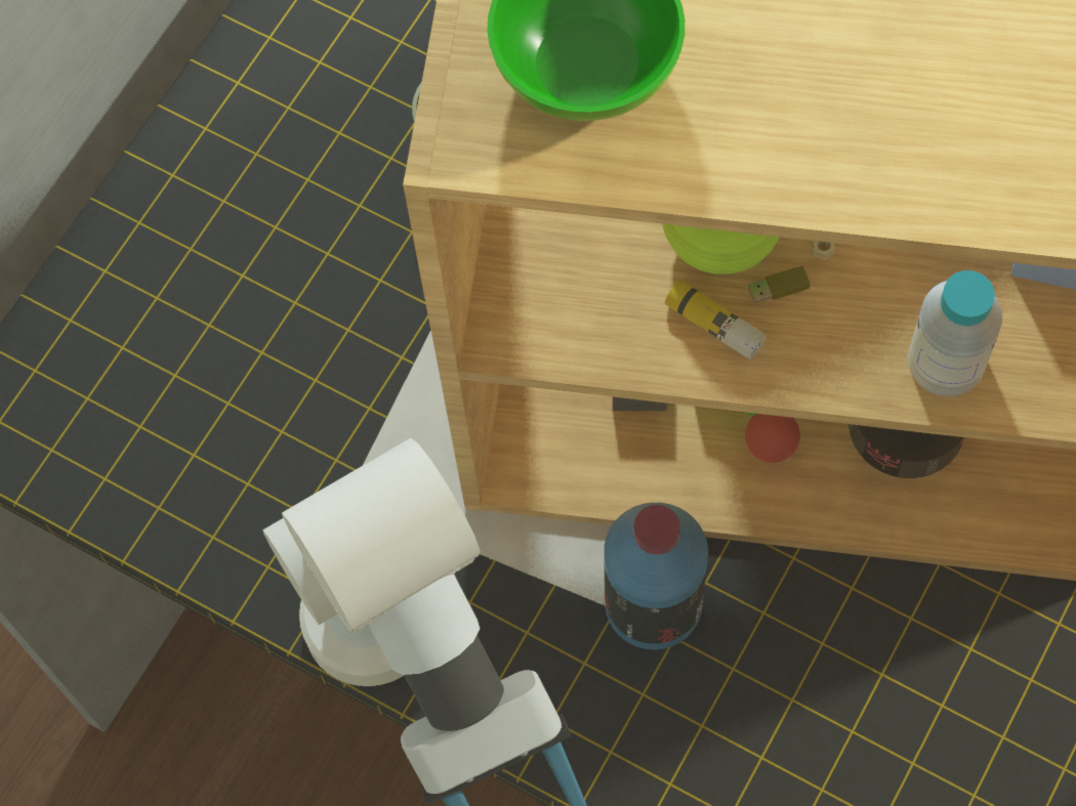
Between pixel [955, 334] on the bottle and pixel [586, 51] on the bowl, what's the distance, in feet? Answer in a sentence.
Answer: I'd say 0.9 feet.
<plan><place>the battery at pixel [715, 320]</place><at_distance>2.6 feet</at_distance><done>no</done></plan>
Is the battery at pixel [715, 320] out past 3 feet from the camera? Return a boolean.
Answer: True
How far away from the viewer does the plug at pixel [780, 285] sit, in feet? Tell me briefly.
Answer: Estimated at 4.6 feet.
